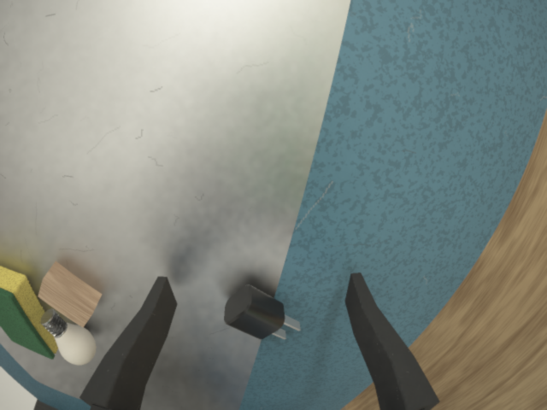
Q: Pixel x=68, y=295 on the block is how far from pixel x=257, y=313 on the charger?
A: 0.121 m.
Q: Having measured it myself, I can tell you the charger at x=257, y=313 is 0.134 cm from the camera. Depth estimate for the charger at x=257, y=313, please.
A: 0.134 cm can't be right. It looks like about 0.134 m.
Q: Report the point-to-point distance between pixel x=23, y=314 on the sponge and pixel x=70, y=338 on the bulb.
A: 0.045 m.
